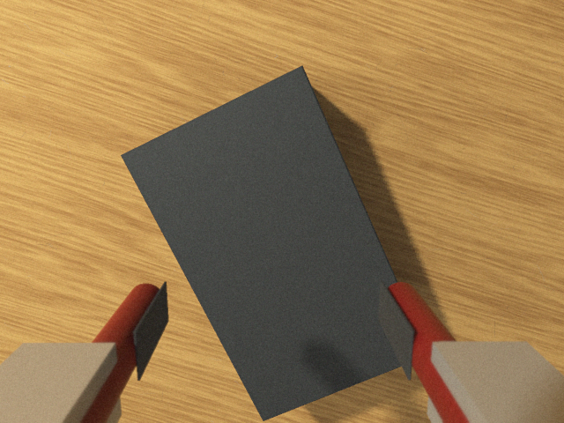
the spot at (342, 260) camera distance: 232 mm
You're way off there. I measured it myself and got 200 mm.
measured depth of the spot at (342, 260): 200 mm
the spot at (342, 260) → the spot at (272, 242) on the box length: 31 mm
